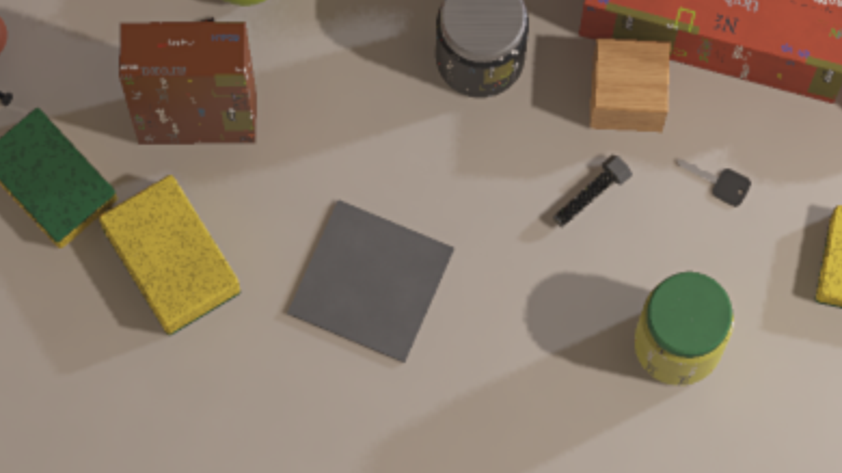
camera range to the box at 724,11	7.5 feet
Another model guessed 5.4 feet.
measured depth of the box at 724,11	7.5 feet
